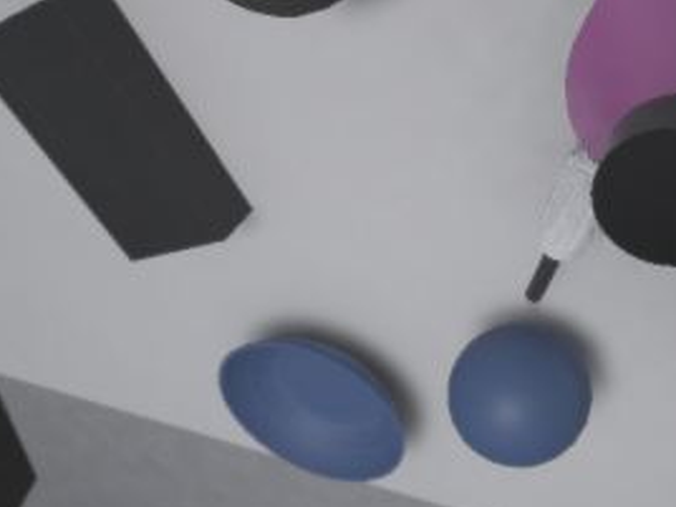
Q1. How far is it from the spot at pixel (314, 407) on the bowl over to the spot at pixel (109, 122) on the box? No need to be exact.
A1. 20 cm

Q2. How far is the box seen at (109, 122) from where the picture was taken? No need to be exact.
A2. 36 cm

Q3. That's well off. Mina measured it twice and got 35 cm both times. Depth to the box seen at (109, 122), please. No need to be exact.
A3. 35 cm

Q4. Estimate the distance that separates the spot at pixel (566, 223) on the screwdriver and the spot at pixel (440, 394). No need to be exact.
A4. 16 cm

